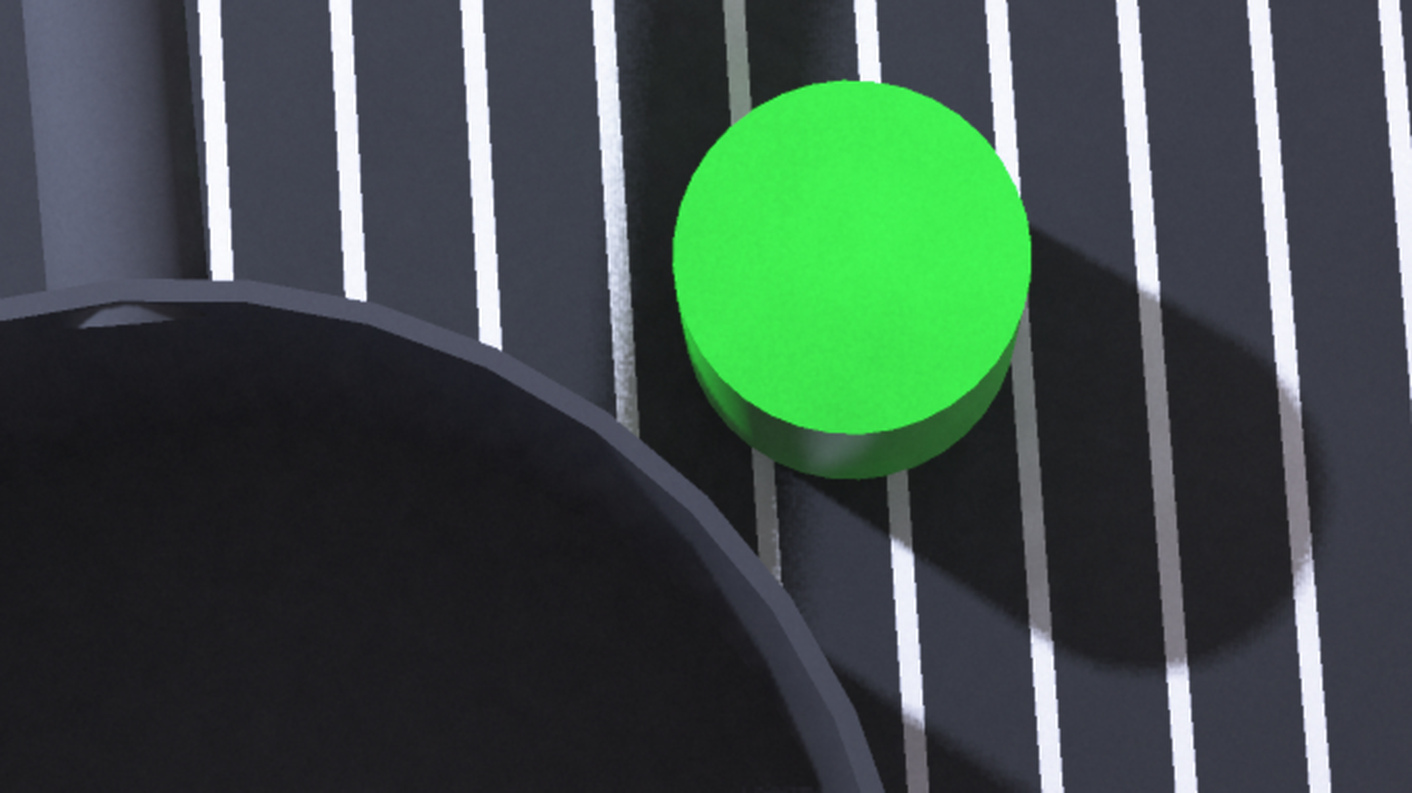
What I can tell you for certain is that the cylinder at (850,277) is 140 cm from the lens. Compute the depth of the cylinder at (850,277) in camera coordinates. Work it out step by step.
Distance ≈ 140.0 cm, as given
There's nothing to calculate: the depth is 140.0 cm.
